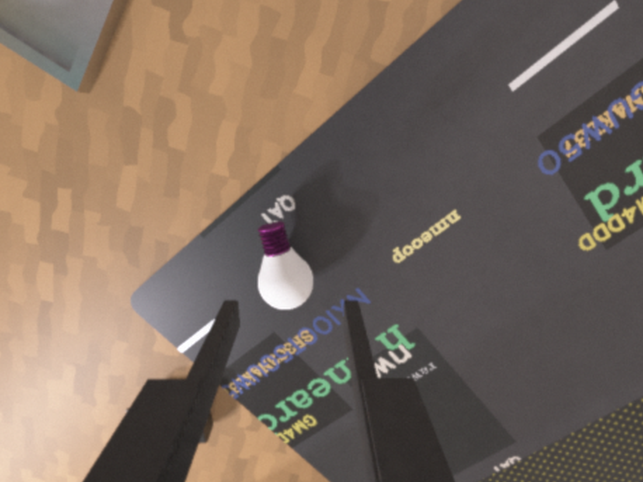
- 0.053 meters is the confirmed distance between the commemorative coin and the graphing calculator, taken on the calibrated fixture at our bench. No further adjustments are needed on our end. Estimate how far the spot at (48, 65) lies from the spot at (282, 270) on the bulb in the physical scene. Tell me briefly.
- Around 0.171 meters, point to point.
